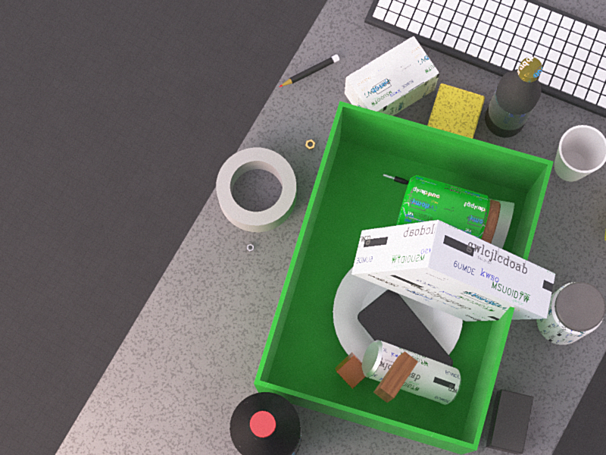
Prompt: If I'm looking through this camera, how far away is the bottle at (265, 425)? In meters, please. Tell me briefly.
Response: Somewhere near 1.5 meters.

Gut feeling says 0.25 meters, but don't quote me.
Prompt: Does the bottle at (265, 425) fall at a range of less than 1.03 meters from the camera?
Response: Nope.

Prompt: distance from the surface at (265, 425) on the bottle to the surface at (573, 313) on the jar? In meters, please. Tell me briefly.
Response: They're about 0.47 meters apart.

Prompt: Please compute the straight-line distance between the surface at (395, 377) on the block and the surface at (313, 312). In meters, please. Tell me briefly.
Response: 0.2 meters

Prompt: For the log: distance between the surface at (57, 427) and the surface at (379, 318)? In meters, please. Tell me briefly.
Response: 0.95 meters

